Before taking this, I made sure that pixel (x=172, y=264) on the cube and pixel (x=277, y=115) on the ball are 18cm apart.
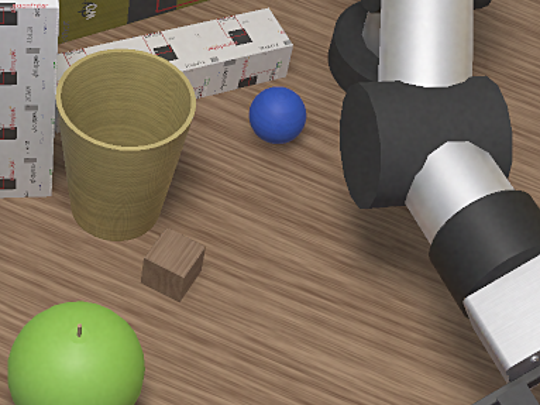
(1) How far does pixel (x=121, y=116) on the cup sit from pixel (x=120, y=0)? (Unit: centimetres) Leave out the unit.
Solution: 17.4
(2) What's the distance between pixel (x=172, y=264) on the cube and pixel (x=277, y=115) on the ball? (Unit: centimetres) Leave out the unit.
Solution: 18
